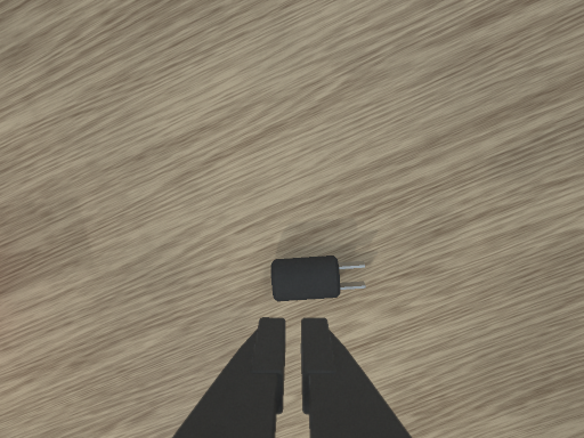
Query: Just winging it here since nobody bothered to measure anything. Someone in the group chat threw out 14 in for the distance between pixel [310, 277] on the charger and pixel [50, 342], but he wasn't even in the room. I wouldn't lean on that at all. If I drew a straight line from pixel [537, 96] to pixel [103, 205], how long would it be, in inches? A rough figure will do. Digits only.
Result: 10
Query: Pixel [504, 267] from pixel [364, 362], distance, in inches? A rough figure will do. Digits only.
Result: 4
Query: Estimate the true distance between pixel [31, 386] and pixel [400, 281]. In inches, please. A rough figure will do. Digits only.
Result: 10
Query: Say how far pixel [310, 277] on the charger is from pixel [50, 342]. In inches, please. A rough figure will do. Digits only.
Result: 7
